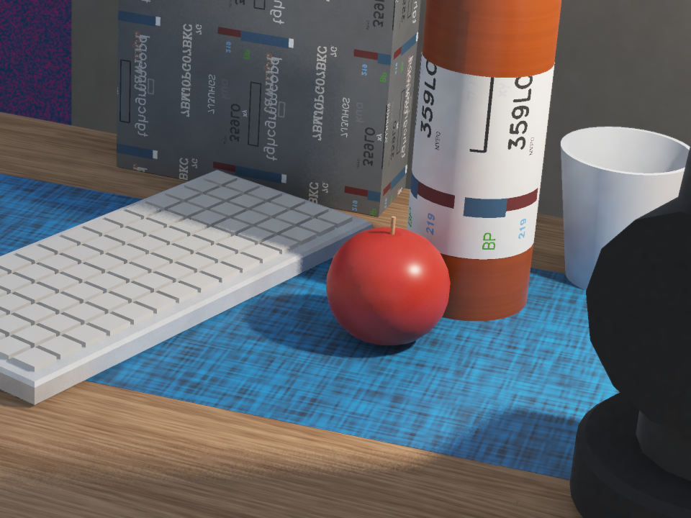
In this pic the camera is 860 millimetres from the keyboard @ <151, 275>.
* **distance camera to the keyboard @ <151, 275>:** 860 millimetres
